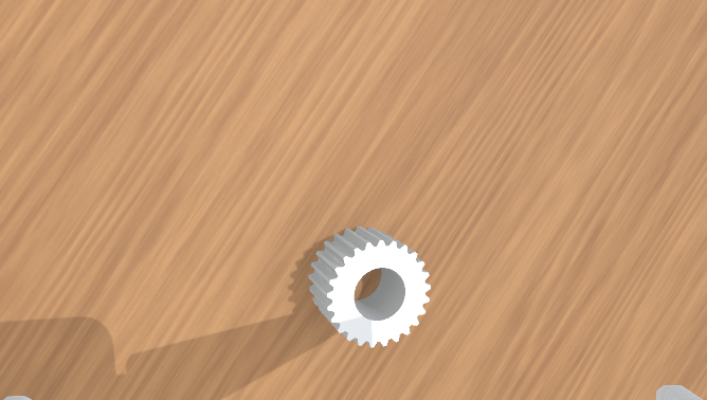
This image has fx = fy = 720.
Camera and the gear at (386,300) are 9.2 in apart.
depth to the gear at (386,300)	9.2 in
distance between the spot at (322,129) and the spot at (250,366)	3.2 in
